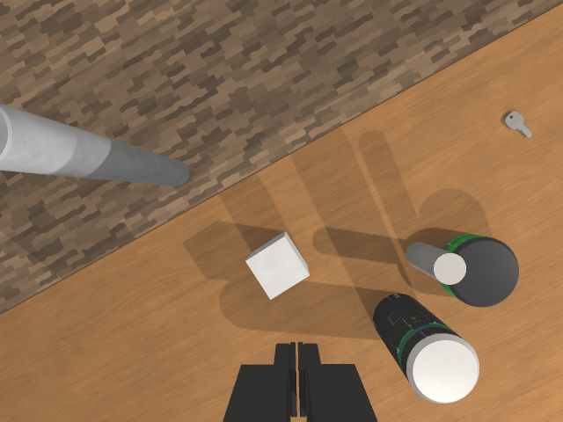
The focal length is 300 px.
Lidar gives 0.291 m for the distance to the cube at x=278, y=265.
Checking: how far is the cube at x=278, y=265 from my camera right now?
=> 0.291 m.
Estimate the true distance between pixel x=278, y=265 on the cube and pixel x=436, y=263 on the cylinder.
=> 0.144 m.
